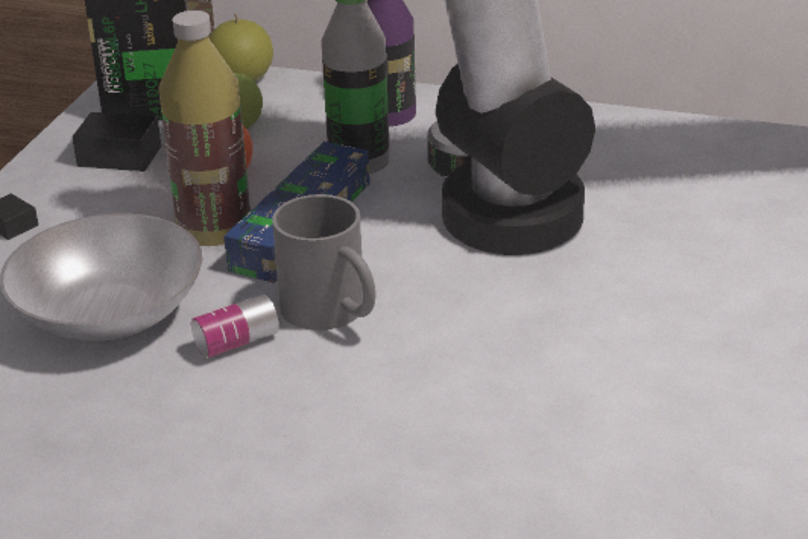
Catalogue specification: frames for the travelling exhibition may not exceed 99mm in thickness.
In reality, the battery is 32mm wide.
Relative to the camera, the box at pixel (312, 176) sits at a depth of 1344mm.
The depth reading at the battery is 1176mm.
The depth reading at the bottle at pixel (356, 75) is 1358mm.
